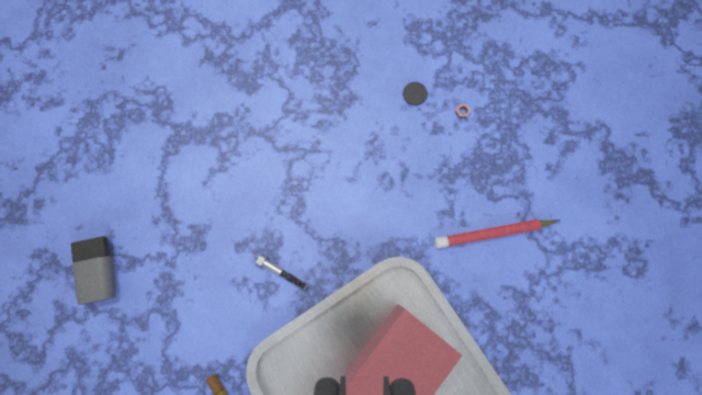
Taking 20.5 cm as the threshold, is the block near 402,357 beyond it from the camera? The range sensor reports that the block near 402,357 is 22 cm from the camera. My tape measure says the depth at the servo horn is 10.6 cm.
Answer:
Yes
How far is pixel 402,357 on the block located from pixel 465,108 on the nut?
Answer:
Approximately 16.7 cm
